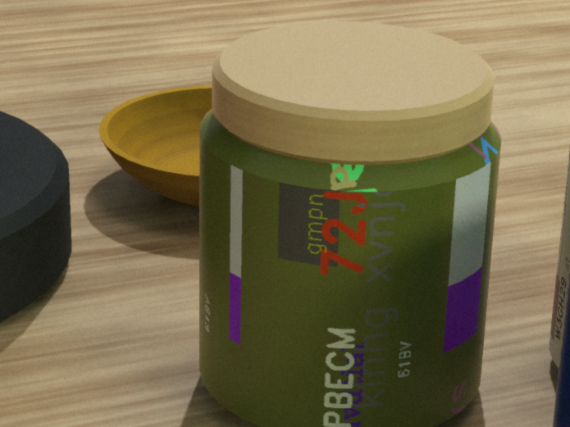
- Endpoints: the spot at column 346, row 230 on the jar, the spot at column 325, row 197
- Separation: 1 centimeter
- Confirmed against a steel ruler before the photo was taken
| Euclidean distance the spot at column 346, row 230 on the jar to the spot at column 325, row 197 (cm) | 1 |
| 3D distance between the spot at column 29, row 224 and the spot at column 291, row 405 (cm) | 11 |
